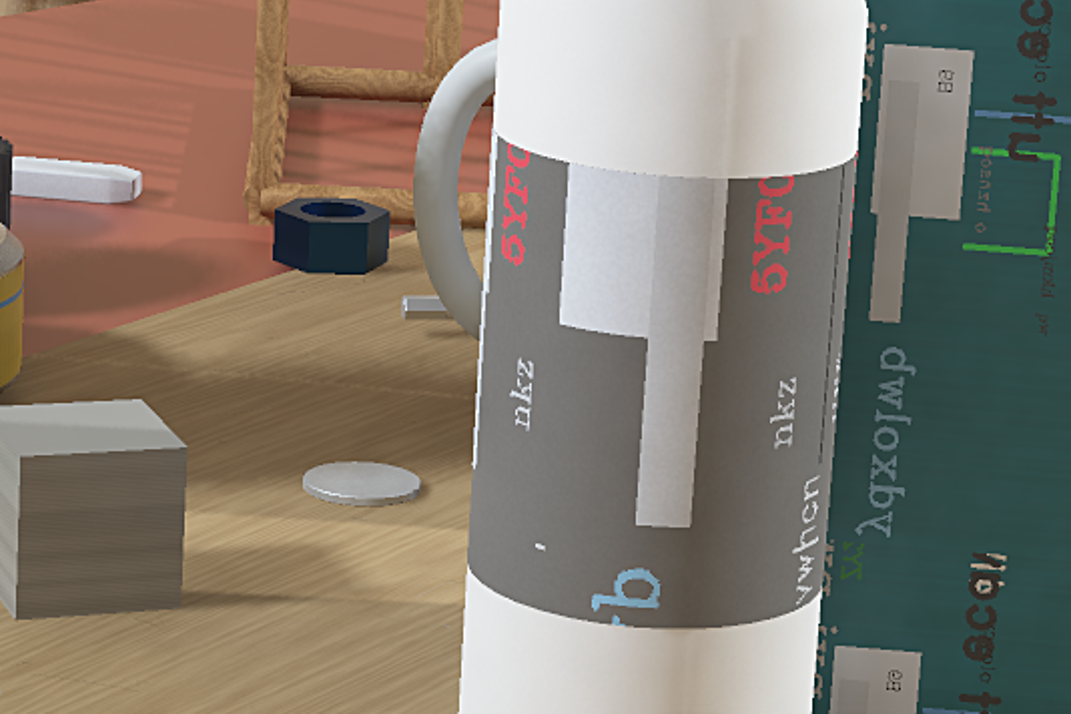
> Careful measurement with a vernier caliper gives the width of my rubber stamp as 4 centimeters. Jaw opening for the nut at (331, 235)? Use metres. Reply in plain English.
It's about 0.029 meters across.
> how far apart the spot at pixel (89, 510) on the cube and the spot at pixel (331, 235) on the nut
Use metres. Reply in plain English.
Around 0.265 meters.
